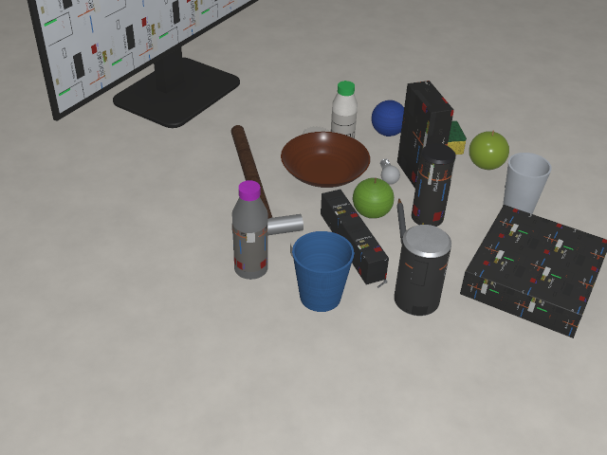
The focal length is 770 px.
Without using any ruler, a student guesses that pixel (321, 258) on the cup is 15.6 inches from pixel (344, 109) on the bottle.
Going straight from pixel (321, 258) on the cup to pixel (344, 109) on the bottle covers 13.6 inches.
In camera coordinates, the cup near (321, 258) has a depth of 43.8 inches.
